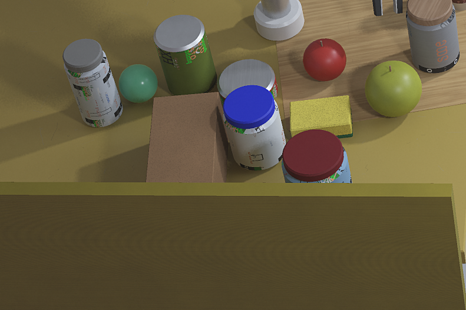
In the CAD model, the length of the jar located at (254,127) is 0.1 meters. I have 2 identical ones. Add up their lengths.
0.2 meters.
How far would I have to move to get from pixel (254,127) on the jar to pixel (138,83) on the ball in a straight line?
About 0.19 meters.
